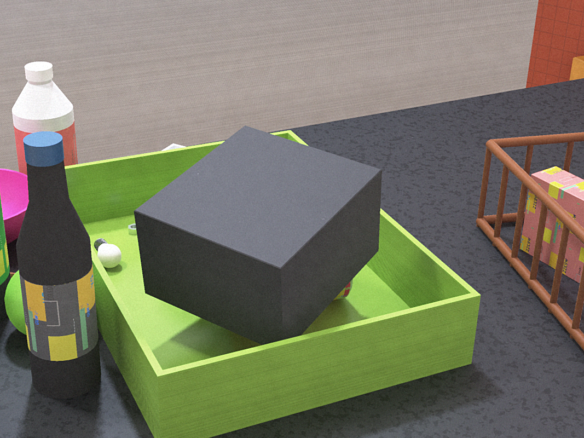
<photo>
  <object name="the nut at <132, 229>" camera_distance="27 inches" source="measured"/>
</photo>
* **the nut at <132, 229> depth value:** 27 inches
